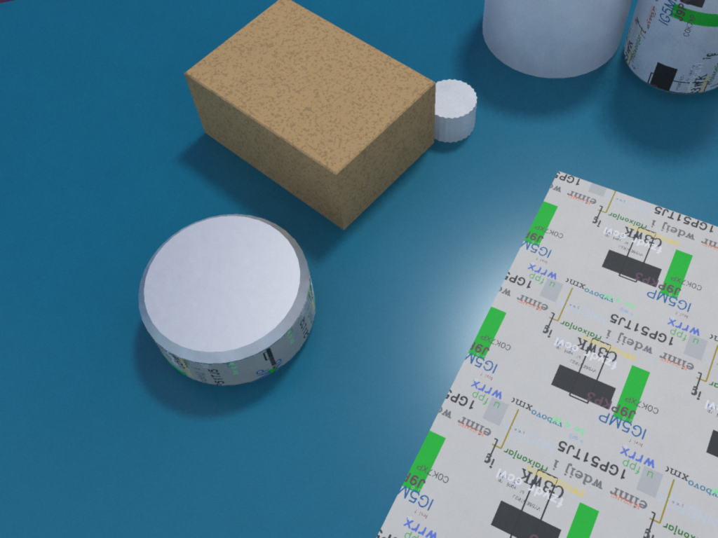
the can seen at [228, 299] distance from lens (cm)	37
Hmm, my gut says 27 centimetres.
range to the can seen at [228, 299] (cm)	37
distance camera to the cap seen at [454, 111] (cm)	44
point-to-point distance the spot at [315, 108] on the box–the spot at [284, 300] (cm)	11
